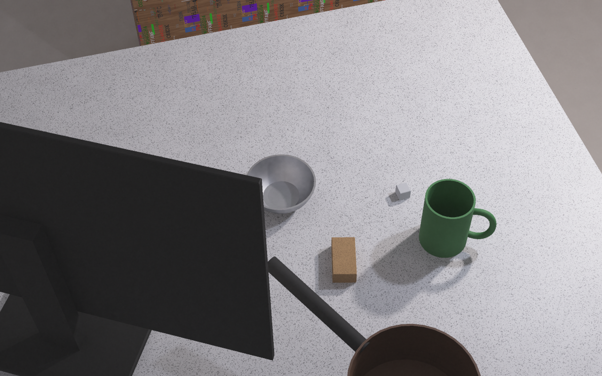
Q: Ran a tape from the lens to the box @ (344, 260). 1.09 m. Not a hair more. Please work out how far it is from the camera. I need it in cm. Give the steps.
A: Distance from the camera = 109.0 cm (given)
Answer: 109.0 cm
